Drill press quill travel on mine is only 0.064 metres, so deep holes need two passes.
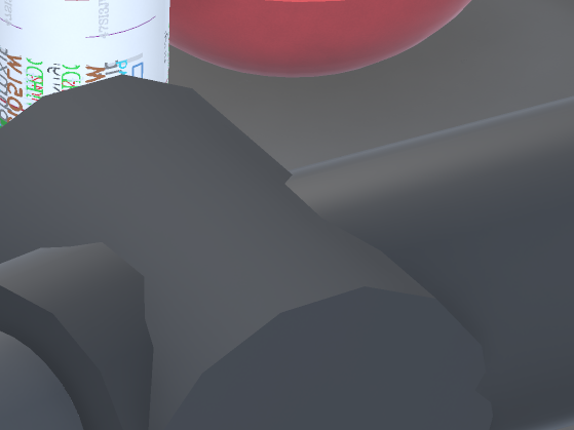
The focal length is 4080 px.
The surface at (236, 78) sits 1.56 metres from the camera.
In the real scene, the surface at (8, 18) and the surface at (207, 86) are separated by 0.16 metres, point to point.
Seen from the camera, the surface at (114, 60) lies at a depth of 1.42 metres.
